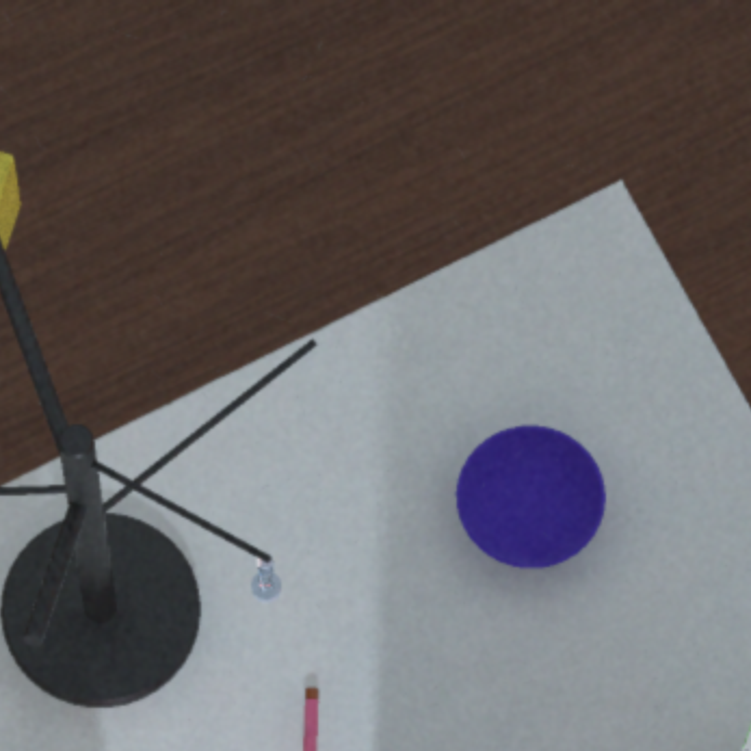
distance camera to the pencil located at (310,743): 374 centimetres.
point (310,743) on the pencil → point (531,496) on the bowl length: 23 centimetres.
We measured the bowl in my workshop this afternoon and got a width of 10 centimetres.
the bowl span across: 10 centimetres.
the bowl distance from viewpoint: 373 centimetres.
